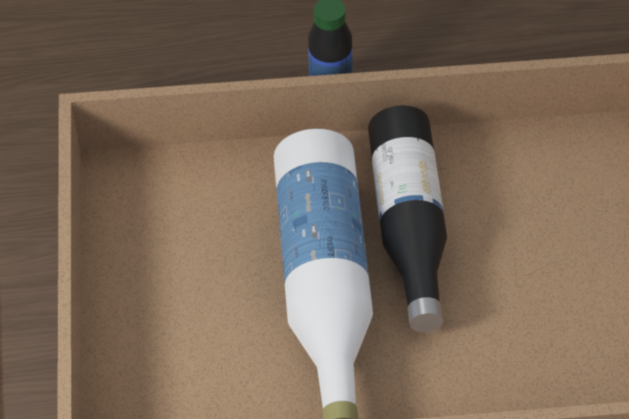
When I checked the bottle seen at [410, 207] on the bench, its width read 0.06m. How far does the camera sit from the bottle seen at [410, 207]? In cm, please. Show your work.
Real size = 6.0 cm (from the question)
Endpoints: (380, 223), (443, 214)
Size in the image = √((443 − 380)² + (223 − 214)²) = 64 px
Focal length ≈ 1820 px
Distance from the camera = focal length × real size ÷ size in the image = 1820 × 6.0 ÷ 64 = 170.6 cm
